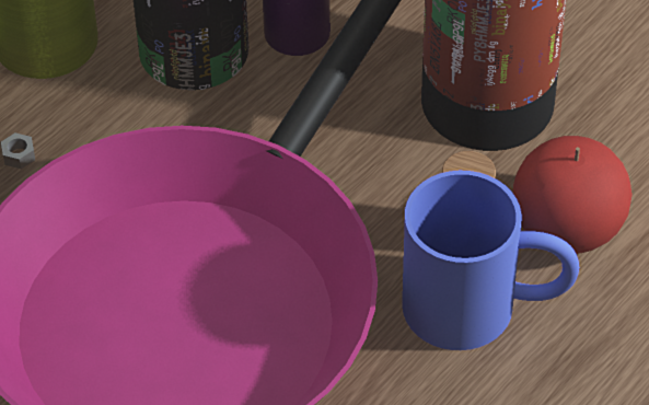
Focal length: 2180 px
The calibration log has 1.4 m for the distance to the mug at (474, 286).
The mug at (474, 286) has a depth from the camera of 1.4 m.
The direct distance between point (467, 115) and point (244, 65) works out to 0.2 m.
